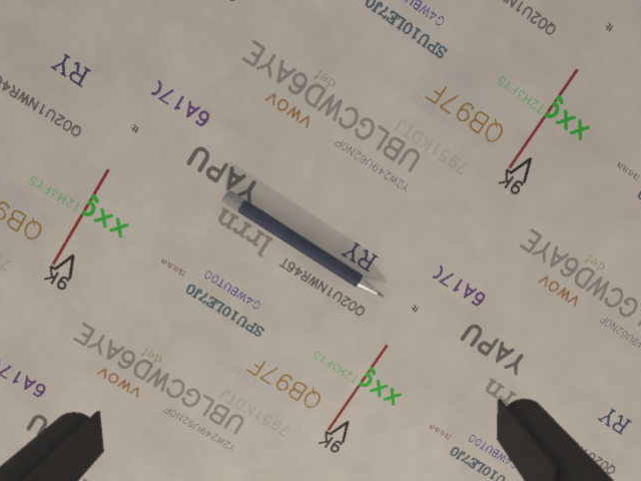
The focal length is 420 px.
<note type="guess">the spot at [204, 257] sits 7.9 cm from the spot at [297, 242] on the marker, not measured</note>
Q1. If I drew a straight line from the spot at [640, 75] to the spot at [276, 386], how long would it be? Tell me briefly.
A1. ~37.2 cm

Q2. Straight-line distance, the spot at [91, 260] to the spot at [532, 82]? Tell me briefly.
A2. Looks like 36.6 cm.

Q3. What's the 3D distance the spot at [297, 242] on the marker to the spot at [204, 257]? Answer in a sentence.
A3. It's about 7.6 cm.

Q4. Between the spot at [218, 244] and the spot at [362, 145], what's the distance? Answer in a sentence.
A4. It's about 13.5 cm.

